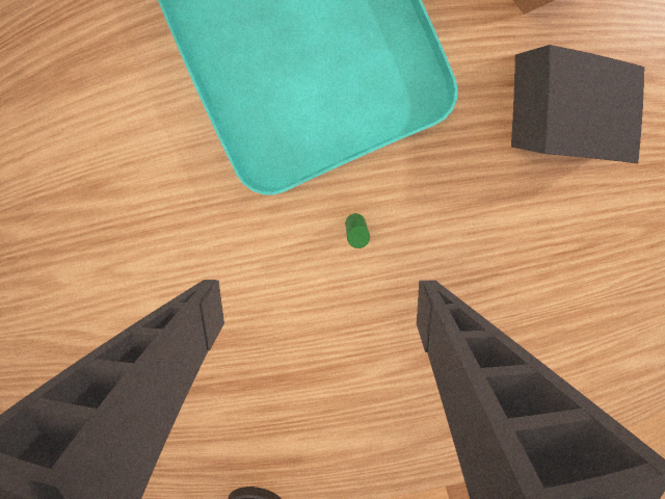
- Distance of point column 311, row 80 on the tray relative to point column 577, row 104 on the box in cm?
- 25 cm
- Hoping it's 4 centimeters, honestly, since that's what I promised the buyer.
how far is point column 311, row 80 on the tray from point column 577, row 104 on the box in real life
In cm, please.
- 25 cm
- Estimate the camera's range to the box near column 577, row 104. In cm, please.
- 31.4 cm
